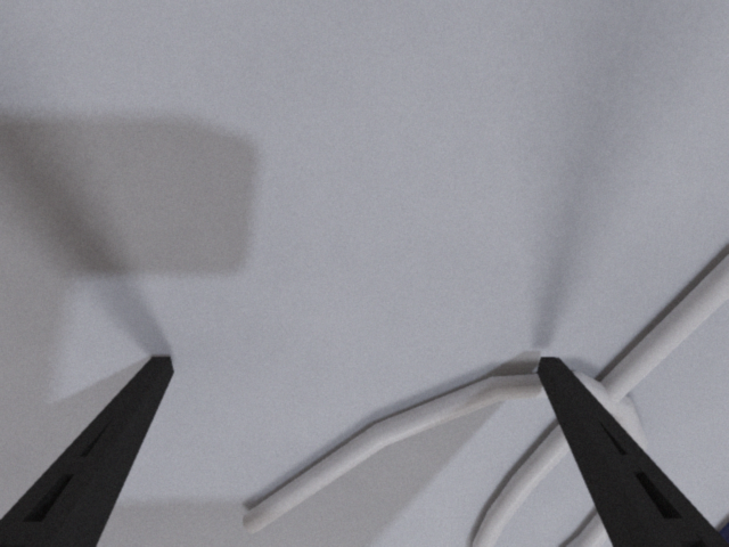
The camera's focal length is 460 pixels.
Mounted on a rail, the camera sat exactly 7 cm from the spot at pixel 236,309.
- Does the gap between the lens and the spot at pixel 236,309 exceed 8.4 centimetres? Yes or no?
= no
